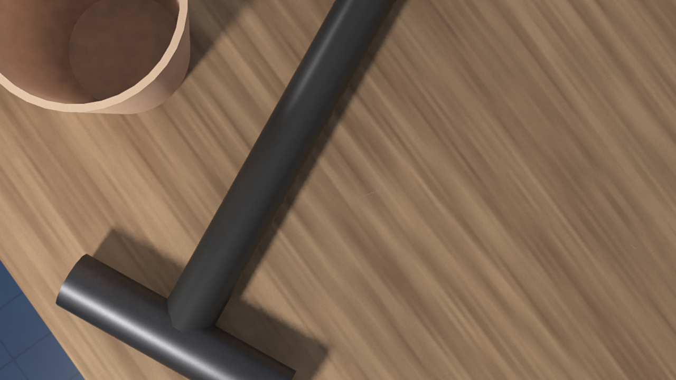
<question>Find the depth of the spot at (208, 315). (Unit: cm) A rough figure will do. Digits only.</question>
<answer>52</answer>
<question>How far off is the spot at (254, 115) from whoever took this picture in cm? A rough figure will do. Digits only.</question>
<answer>55</answer>
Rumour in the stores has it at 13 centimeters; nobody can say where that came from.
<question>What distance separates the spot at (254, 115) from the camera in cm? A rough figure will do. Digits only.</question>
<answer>55</answer>
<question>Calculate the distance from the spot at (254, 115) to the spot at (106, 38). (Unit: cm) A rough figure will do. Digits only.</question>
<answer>8</answer>
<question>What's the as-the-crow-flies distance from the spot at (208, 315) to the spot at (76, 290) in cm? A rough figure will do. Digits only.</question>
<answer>6</answer>
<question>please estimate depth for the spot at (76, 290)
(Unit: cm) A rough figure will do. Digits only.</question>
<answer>52</answer>
